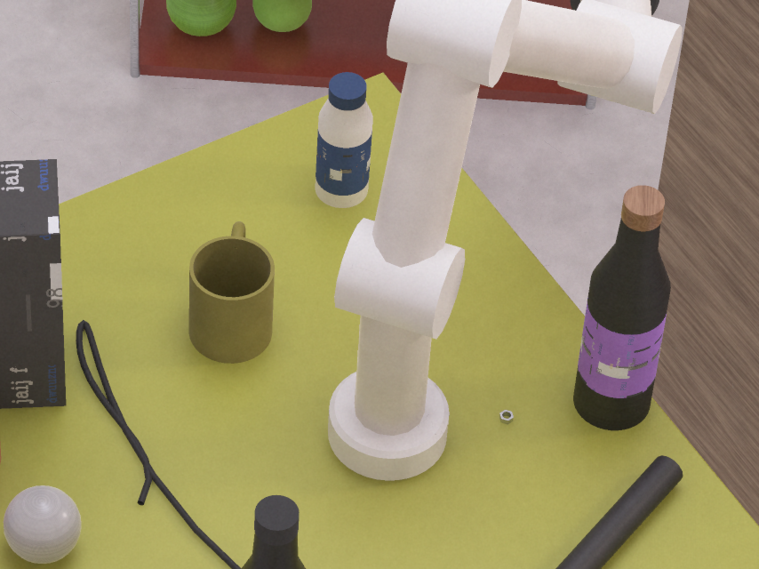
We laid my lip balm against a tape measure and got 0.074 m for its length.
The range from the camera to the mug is 2.61 m.
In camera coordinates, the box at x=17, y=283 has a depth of 2.52 m.
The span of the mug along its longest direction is 0.11 m.
